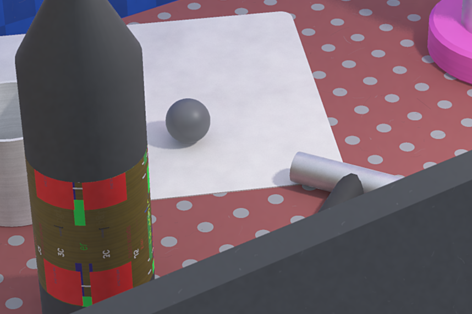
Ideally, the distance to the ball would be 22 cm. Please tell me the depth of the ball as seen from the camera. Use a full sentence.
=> Along the camera's viewing axis, the ball is 139.4 cm out.
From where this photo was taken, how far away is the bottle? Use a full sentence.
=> In camera coordinates, the bottle has a depth of 109.9 cm.
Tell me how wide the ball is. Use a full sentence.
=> The true width of the ball is 3.9 cm.
